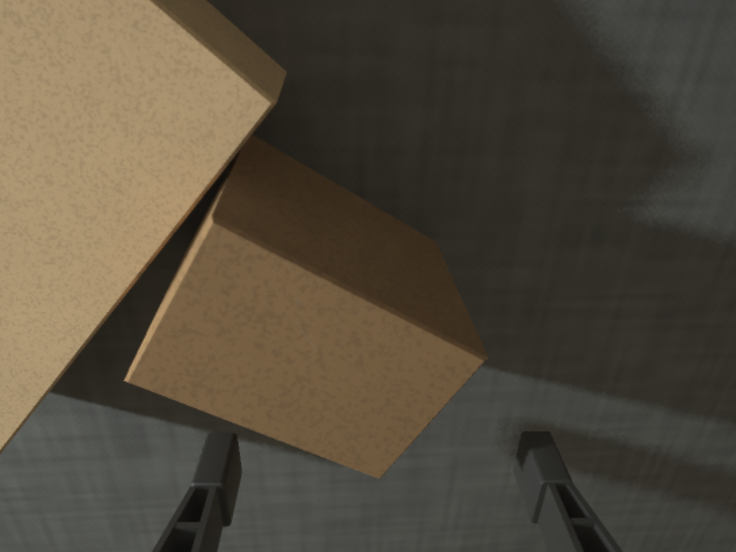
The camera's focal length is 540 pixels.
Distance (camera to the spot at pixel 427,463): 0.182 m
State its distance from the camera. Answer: 0.182 m
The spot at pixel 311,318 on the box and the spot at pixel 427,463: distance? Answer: approximately 0.113 m
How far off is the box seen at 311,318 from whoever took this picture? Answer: approximately 0.09 m
